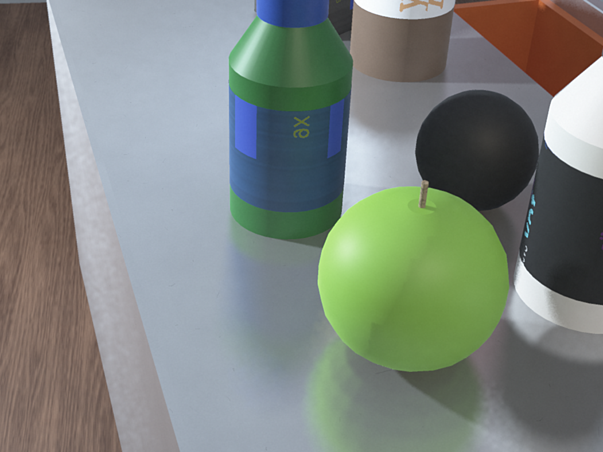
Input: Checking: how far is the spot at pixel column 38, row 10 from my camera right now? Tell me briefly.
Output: 125.5 cm, roughly.
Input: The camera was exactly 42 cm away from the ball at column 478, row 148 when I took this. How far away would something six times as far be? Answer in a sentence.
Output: It works out to 252 cm.
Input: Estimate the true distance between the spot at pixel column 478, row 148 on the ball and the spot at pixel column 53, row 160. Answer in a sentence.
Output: It comes to 63.2 cm.
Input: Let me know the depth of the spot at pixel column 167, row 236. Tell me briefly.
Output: 43.2 cm from the camera.
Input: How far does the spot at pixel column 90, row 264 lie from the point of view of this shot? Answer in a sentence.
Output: The camera is 66 cm from the spot at pixel column 90, row 264.
